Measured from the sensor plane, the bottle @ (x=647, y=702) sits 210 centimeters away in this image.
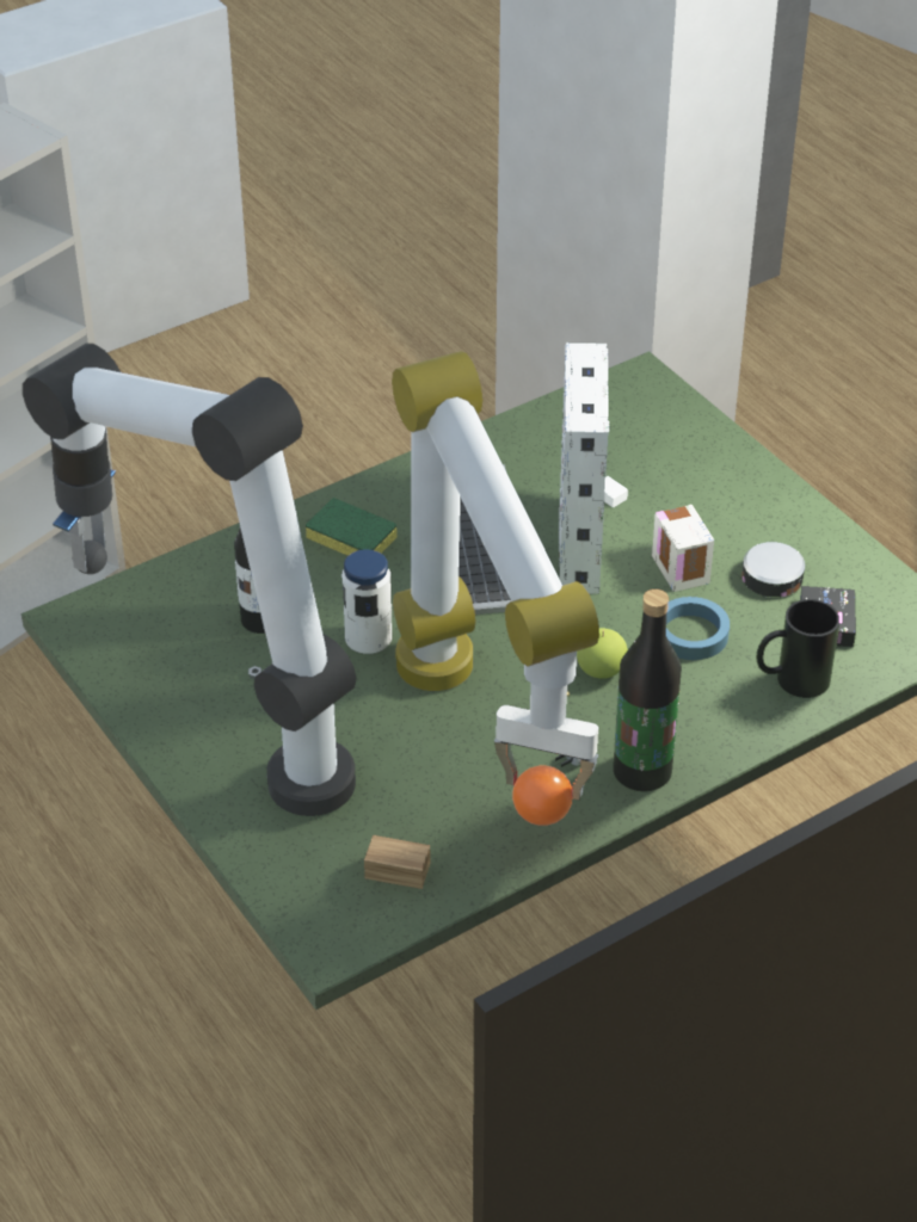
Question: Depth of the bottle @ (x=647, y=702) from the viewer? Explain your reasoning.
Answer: Depth = 210.0 cm (from the question)
So the depth is 210.0 cm.
